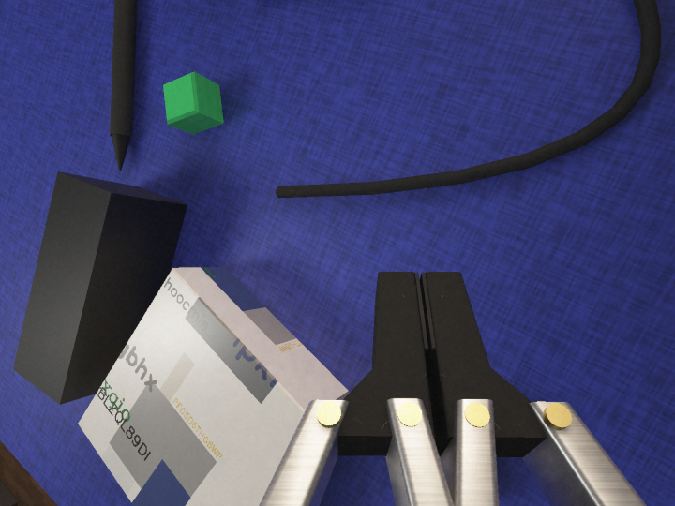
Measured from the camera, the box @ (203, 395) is 19.9 centimetres away.
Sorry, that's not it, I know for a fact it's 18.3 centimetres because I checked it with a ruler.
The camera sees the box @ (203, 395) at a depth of 18.3 centimetres.
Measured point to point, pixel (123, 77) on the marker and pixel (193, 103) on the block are 7 centimetres apart.
